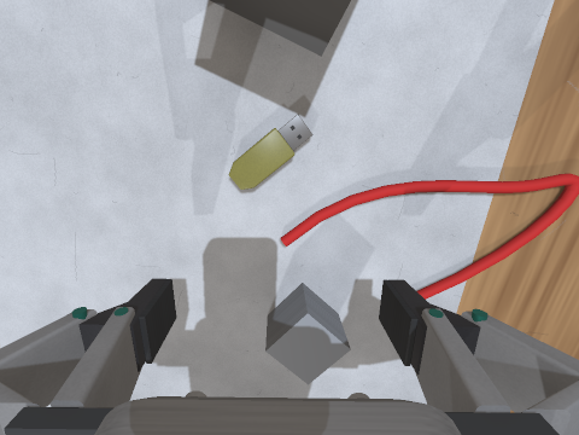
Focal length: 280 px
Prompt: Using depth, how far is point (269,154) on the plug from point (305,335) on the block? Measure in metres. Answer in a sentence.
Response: The distance is about 0.089 m.

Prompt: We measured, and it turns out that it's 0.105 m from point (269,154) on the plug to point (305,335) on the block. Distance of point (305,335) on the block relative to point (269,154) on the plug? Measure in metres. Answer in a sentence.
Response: It's 0.105 m.

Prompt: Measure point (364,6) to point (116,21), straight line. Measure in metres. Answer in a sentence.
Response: It comes to 0.132 m.

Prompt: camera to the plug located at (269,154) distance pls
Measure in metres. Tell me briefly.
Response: 0.158 m.

